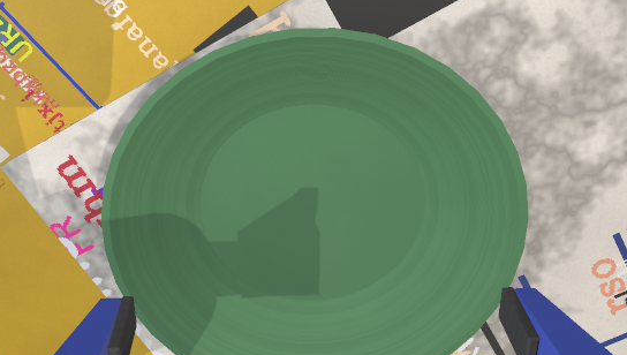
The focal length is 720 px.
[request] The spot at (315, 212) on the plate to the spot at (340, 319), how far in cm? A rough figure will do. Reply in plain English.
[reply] Roughly 5 cm.
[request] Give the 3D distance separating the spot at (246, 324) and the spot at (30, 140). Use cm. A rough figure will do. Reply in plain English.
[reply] That's roughly 12 cm.
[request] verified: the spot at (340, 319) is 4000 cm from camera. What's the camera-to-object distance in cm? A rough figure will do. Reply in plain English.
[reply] It looks closer to 31 cm, so I'd double-check that 4000 cm.
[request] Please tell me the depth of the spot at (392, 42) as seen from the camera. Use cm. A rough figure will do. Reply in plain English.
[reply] 24 cm, roughly.
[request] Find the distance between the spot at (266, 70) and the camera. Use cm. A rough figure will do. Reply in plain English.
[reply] I'd estimate 25 cm.
